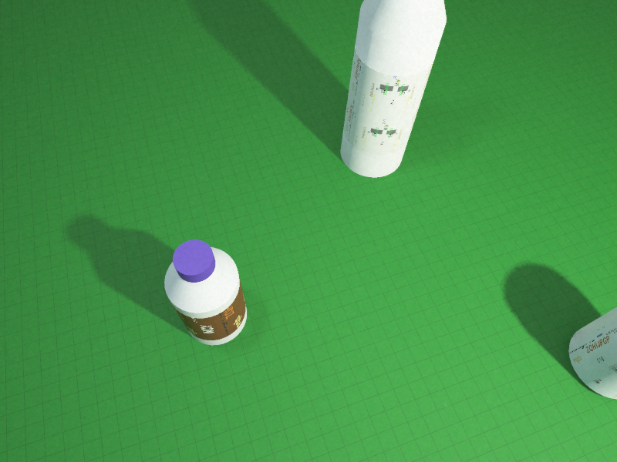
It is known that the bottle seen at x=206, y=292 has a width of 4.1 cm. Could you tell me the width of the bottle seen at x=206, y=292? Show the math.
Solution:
Physical size = 4.1 cm, as given
So the width is 4.1 cm.
